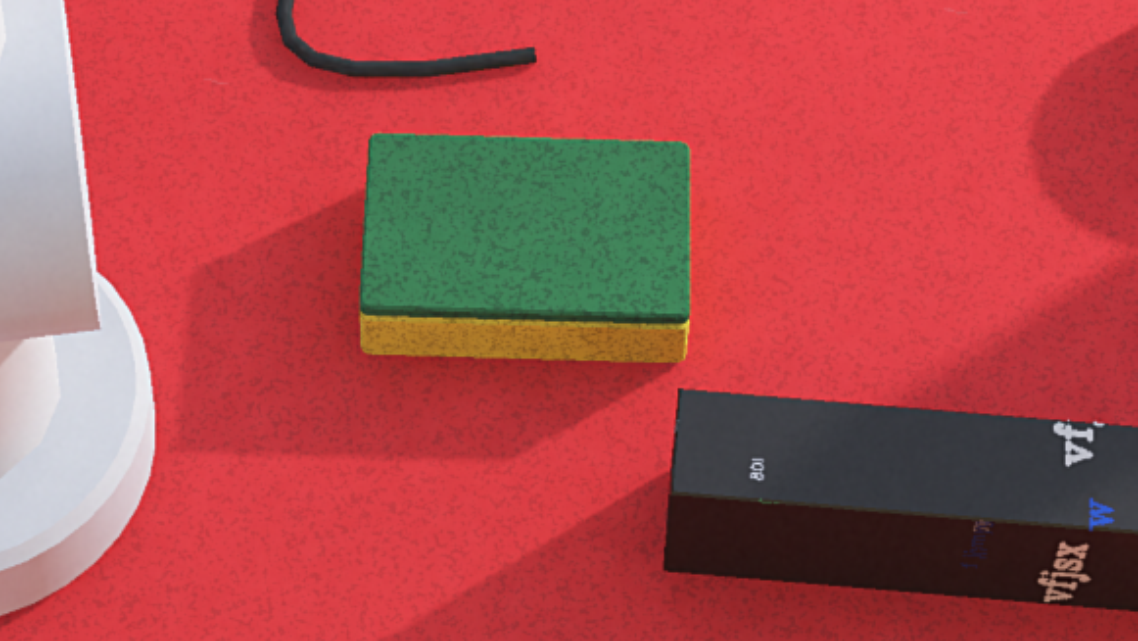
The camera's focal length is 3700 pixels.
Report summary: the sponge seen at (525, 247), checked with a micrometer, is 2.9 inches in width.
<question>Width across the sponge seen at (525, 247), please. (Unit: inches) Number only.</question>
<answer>2.9</answer>
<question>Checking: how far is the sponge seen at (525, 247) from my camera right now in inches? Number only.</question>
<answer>46.7</answer>
